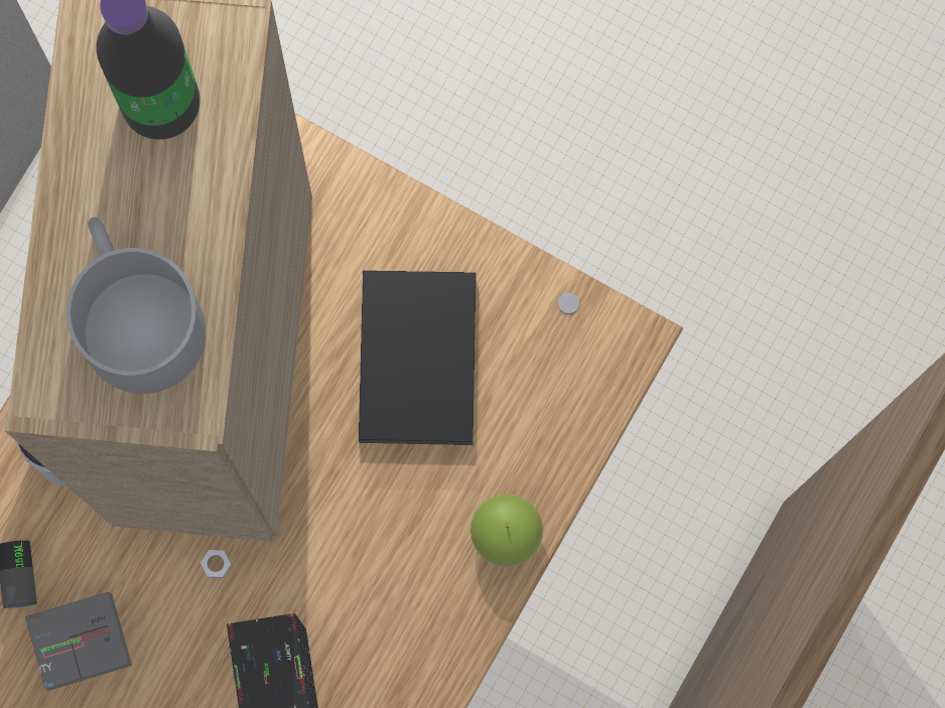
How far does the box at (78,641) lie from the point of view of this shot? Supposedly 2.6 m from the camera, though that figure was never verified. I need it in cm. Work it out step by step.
Real span ≈ 8.5 cm
Edges: (35, 654), (121, 628)
Span in pixels = √((121 − 35)² + (654 − 628)²) = 90 px
Focal length ≈ 2580 px
Distance = focal length × real span / span in pixels = 2580 × 8.5 / 90 = 243.7 cm
